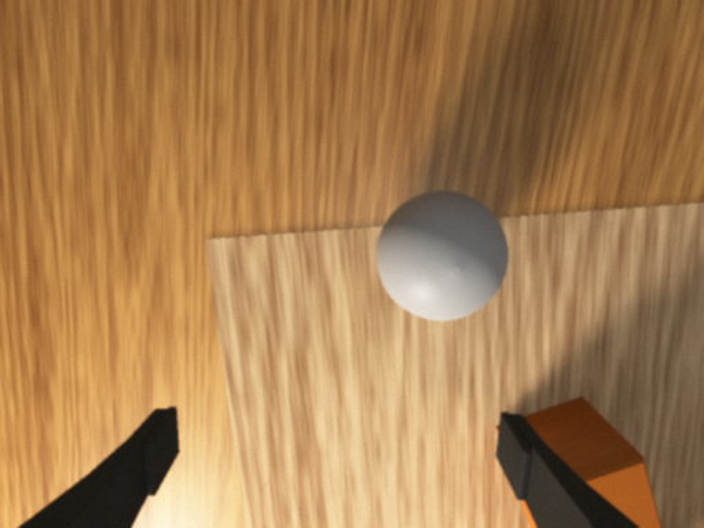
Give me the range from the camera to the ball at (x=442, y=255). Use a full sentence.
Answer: Measured from the camera, the ball at (x=442, y=255) is 0.175m away.
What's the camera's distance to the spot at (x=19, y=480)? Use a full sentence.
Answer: The distance between the lens and the spot at (x=19, y=480) is 0.256m.
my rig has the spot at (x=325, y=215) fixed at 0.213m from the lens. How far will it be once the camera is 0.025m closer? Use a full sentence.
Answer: That would be 0.188m.
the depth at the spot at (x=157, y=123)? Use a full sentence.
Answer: The distance from the camera to the spot at (x=157, y=123) is 0.202m.
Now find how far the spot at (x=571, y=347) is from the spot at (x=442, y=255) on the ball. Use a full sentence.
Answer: Measured point to point, the spot at (x=442, y=255) on the ball and the spot at (x=571, y=347) are 0.111m apart.
